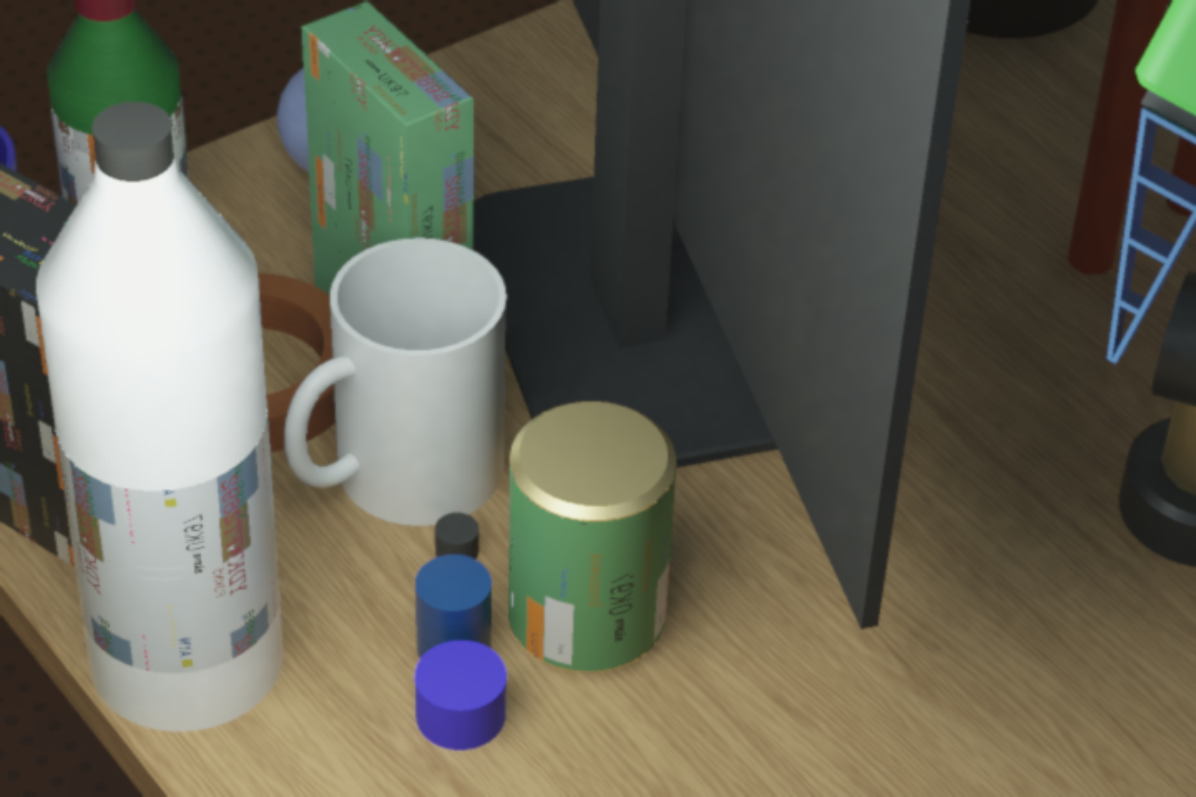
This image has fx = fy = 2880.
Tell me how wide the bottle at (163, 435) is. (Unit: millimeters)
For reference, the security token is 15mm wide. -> 86 millimetres
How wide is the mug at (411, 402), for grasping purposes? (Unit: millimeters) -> 97 millimetres
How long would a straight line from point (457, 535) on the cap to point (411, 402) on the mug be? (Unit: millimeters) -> 73 millimetres
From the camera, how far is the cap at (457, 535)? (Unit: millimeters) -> 1365 millimetres
